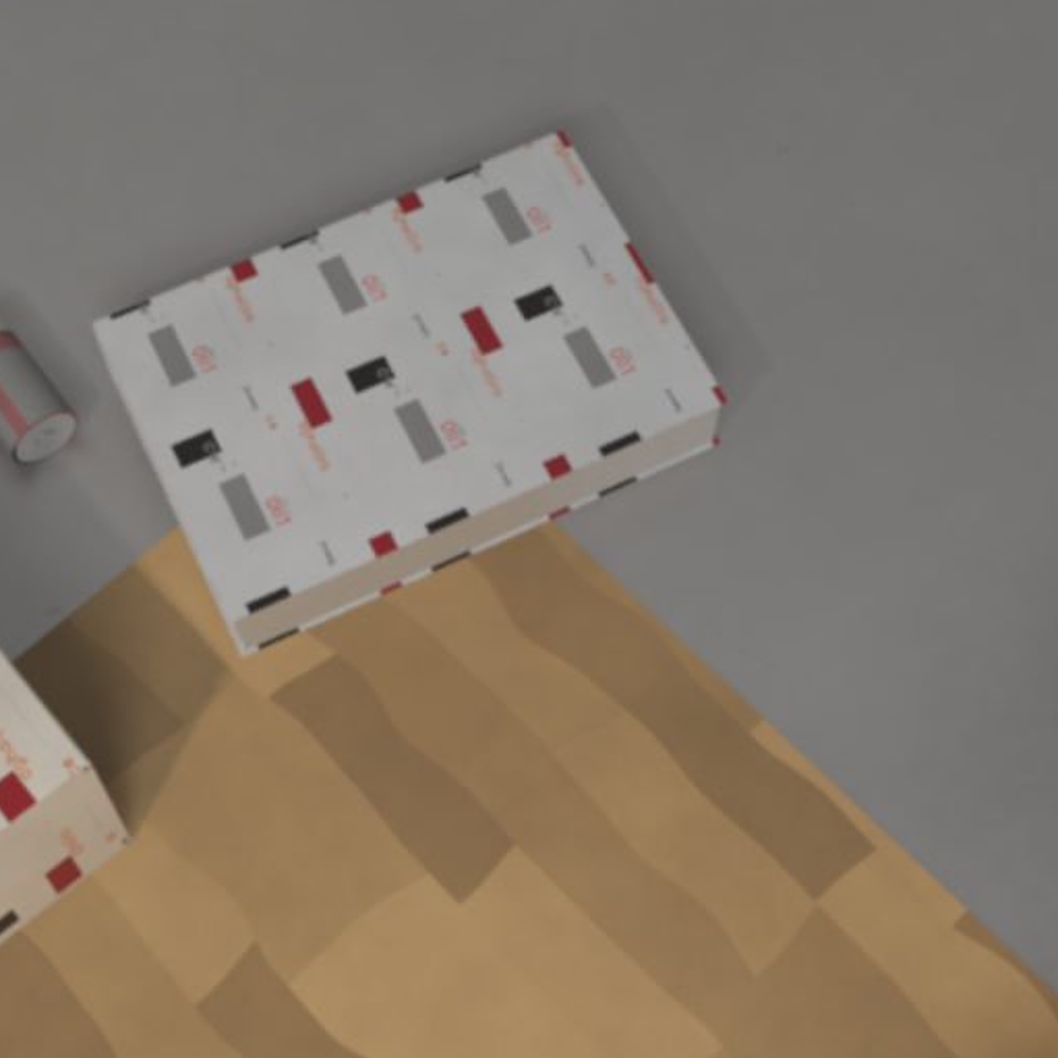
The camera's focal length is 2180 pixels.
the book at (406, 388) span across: 12.6 cm.
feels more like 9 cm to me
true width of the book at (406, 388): 12.6 cm.
